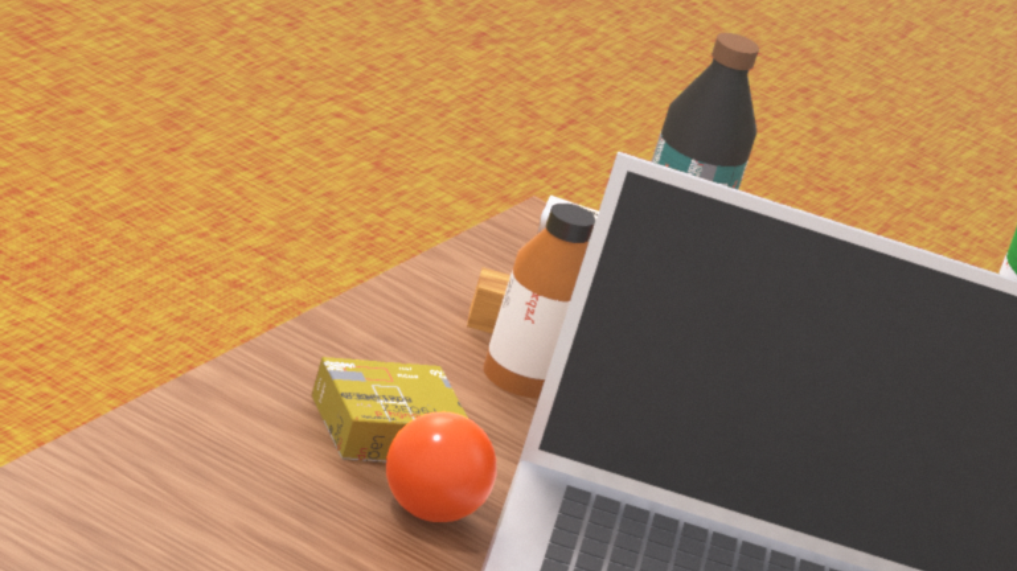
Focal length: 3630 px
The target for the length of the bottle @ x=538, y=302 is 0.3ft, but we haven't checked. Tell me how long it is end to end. 0.4ft.
